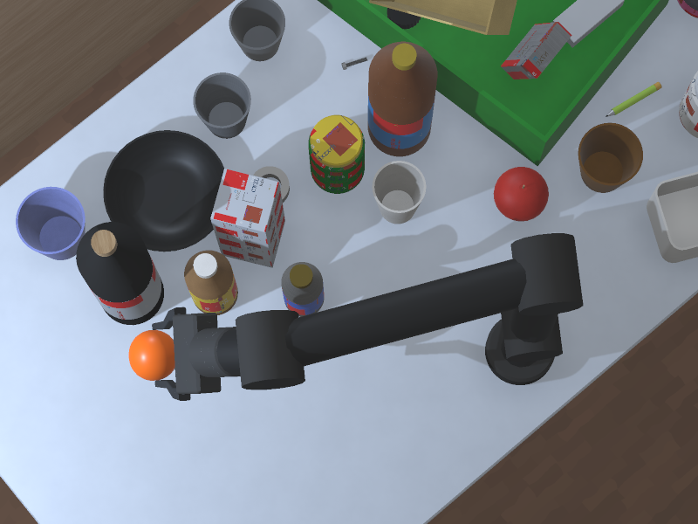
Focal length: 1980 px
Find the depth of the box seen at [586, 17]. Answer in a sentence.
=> I'd estimate 2.76 m.
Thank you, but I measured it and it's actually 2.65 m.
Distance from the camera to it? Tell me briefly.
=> Depth: 2.65 m.
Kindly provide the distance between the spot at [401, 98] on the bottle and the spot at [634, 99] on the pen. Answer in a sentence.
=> It comes to 0.4 m.
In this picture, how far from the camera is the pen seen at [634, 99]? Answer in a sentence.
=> The depth is 2.64 m.
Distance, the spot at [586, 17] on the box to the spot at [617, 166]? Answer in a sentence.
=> It comes to 0.21 m.
